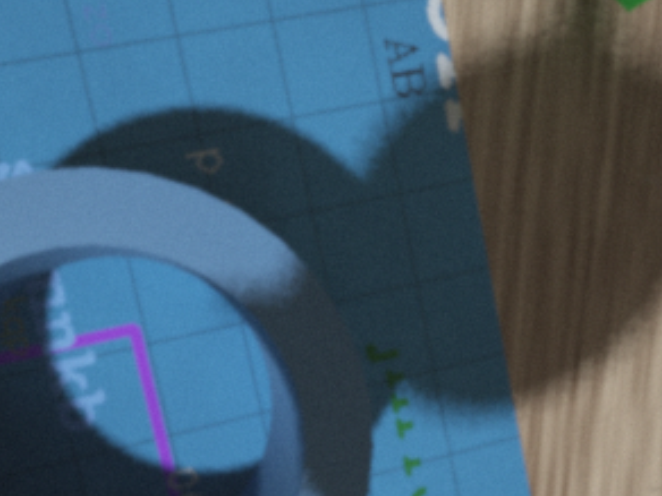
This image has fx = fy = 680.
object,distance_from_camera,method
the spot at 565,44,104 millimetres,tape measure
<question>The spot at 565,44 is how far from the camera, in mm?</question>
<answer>104 millimetres</answer>
